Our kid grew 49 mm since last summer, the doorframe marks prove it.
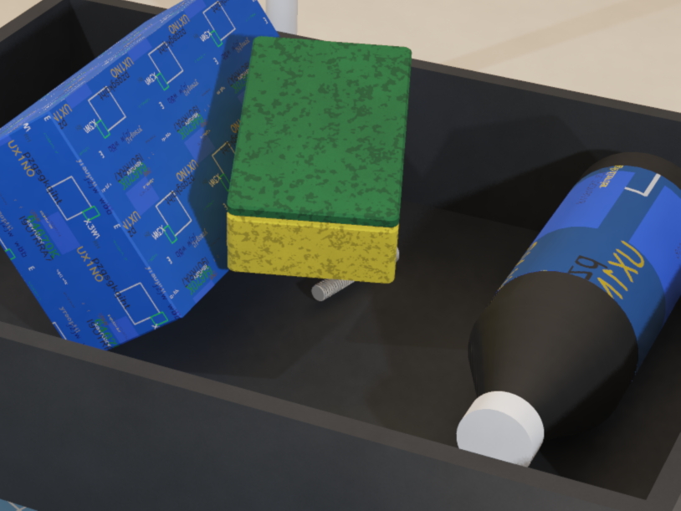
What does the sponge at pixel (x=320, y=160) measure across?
Approx. 69 mm
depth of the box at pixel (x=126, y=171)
Approx. 805 mm
